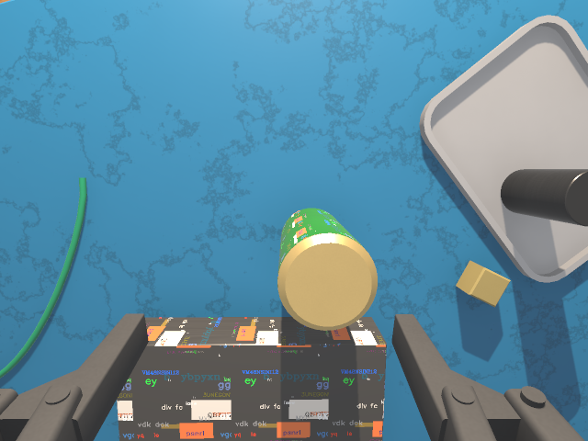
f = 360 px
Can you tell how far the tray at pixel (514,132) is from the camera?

12.2 inches

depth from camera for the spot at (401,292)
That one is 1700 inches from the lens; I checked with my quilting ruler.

About 13 inches, going by the photo. Is 1700 inches a typo?

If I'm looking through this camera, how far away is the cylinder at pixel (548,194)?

10.1 inches

